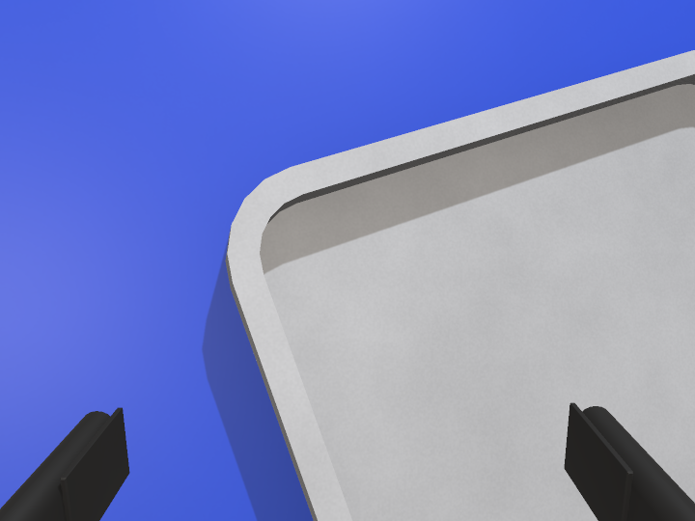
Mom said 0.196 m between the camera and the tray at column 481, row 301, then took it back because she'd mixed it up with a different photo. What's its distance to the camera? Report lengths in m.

around 0.153 m

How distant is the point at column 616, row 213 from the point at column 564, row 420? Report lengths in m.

around 0.064 m

